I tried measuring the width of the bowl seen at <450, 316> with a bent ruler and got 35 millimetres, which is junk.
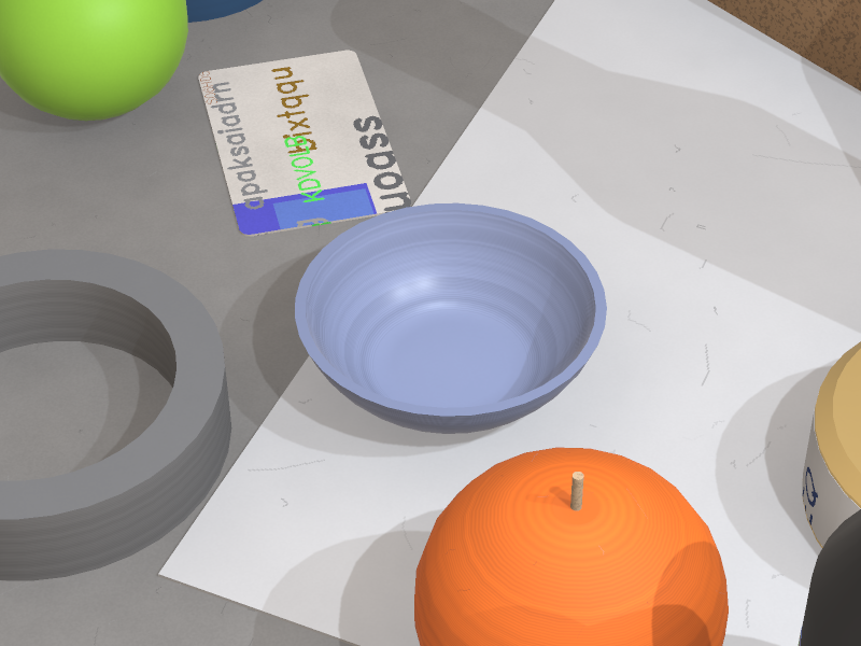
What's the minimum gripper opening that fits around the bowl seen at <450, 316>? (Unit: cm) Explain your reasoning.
Distance from the camera ≈ 54.6 cm
Opposite edges: (295, 318), (605, 318)
Size in pixels = 605 − 295 = 310 px
Focal length ≈ 2010 px
Actual size = distance from the camera × size in pixels / focal length = 54.6 × 310 / 2010 = 8.4 cm
